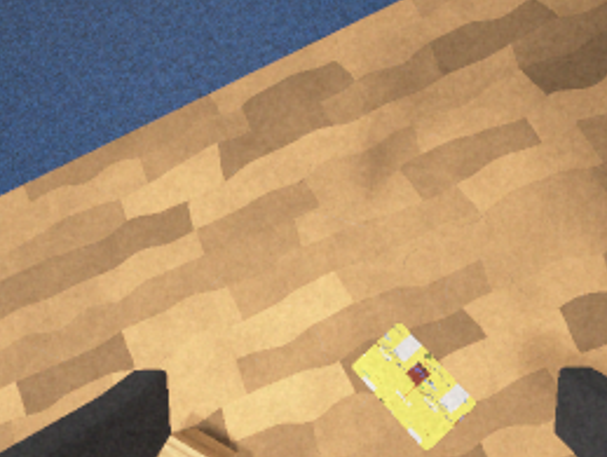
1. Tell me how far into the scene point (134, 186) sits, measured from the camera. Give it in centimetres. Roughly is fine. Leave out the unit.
47
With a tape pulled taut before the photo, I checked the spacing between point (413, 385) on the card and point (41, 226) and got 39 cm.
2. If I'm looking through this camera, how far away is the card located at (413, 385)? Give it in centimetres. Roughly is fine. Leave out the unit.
35
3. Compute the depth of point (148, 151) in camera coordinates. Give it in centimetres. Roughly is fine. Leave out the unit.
48
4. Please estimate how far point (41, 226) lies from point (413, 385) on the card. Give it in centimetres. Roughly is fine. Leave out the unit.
39
